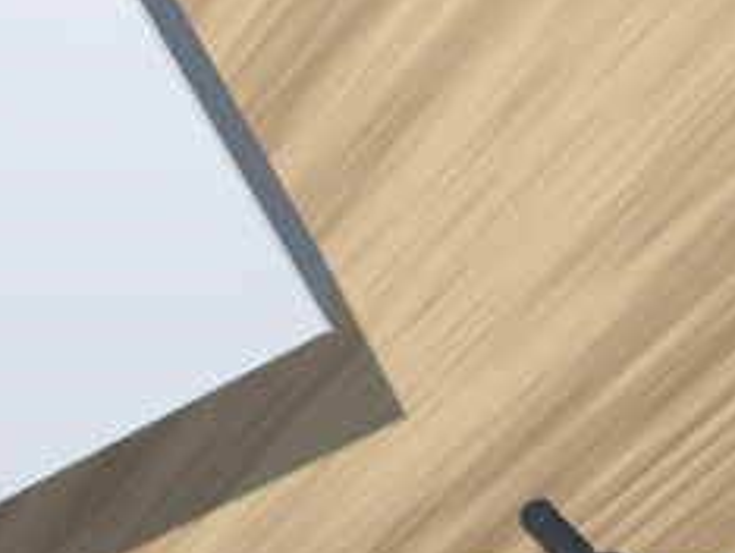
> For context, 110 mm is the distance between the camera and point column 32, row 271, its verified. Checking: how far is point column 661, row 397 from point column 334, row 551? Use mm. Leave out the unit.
77
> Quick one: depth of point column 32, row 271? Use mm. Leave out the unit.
110
